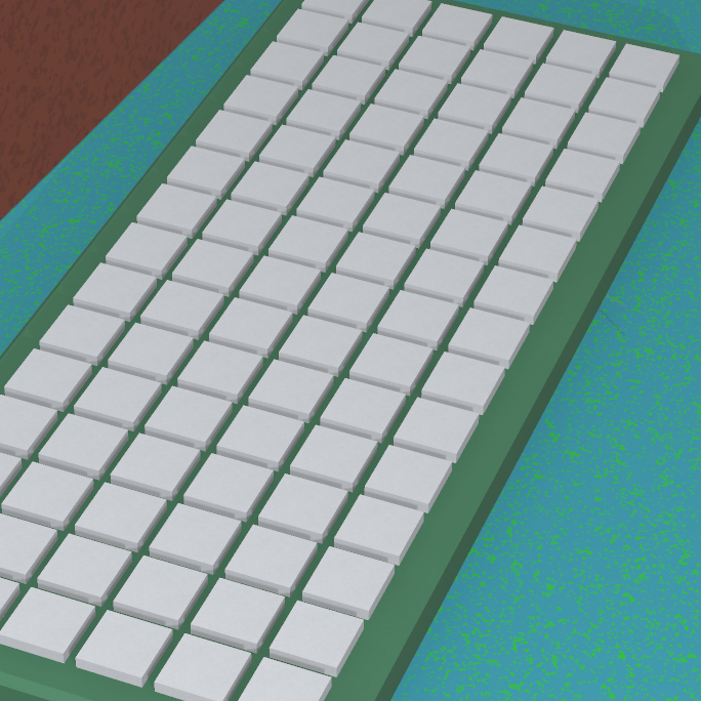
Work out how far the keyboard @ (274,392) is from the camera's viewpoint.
I'd say 65.2 cm.
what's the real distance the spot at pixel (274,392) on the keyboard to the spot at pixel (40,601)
Just about 8.9 cm.
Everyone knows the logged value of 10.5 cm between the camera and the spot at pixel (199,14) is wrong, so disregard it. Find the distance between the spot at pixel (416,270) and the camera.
Approximately 69.1 cm.
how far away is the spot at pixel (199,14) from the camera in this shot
Approximately 145.9 cm.
